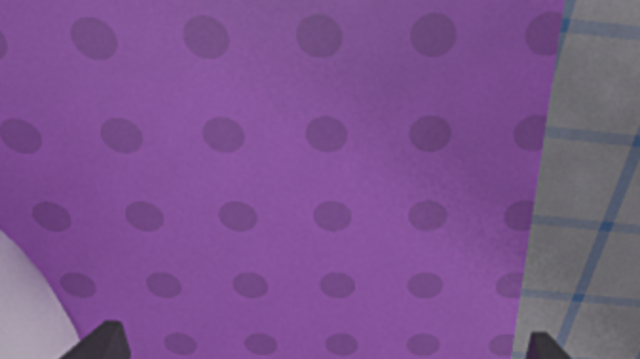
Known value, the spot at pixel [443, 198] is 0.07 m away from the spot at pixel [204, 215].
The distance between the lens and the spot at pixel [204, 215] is 0.19 m.
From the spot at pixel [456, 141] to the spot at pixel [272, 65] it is 0.05 m.
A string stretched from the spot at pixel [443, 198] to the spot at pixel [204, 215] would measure 0.07 m.
